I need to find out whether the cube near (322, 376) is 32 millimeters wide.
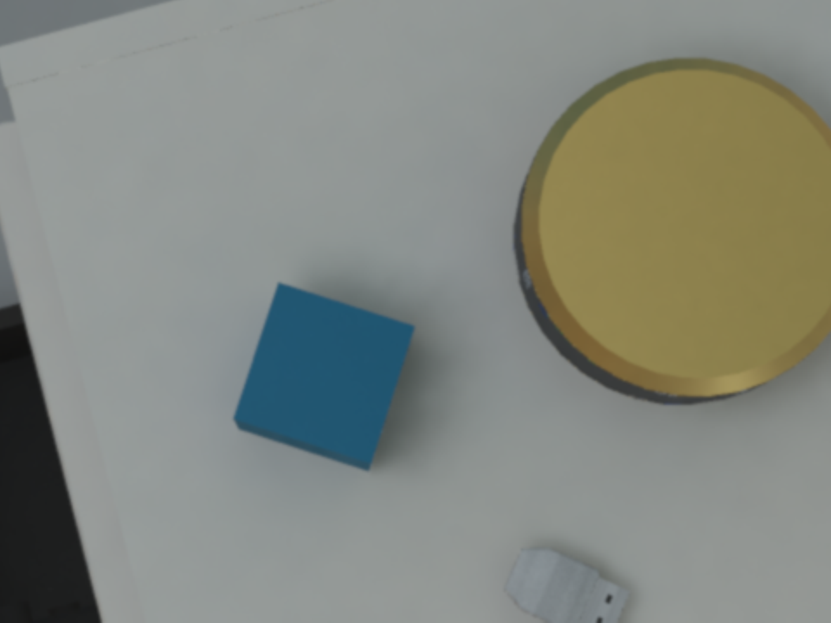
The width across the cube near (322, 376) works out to 35 millimeters.
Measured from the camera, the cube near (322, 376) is 565 millimeters away.
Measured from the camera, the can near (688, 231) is 571 millimeters away.
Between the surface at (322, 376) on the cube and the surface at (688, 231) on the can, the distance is 97 millimeters.
